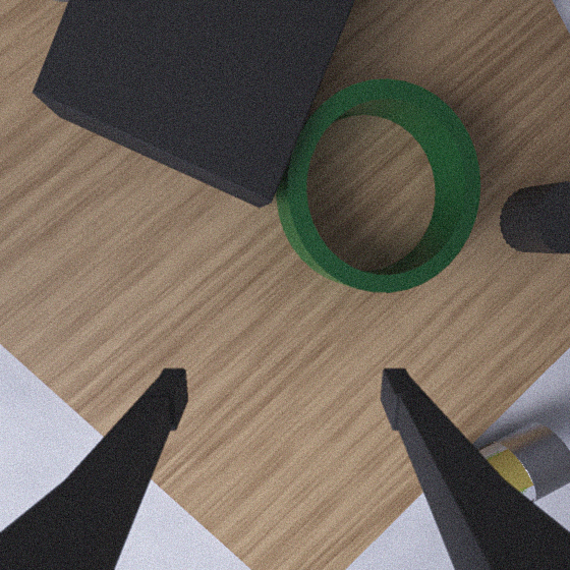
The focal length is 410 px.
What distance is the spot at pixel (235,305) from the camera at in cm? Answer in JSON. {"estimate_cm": 19.4}
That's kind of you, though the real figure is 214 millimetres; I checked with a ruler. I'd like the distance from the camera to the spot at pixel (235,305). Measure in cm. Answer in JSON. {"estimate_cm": 21.4}
